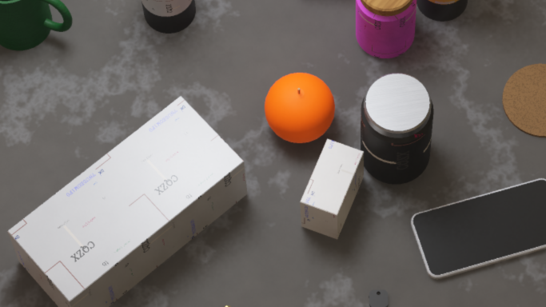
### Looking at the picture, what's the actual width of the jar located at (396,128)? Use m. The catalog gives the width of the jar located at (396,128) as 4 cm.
0.04 m, as you mentioned.

